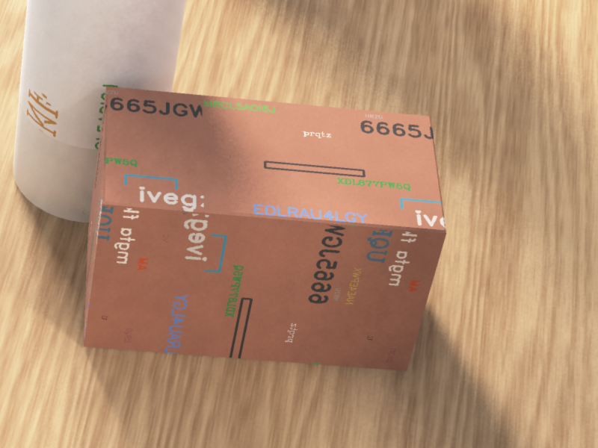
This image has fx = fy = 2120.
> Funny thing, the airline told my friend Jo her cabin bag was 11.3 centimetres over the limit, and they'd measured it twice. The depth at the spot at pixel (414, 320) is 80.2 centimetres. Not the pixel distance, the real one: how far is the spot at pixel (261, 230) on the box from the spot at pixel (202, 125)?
5.2 centimetres.
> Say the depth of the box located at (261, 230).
76.5 centimetres.
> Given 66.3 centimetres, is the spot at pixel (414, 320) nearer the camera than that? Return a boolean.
False
